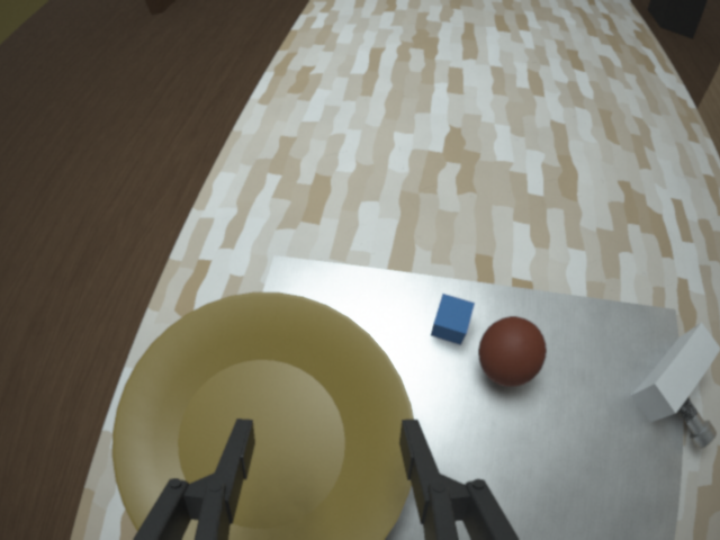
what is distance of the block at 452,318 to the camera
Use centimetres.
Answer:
About 25.2 centimetres.
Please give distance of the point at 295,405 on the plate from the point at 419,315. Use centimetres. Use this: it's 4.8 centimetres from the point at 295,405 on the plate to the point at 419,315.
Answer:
From what you told me, 4.8 centimetres.
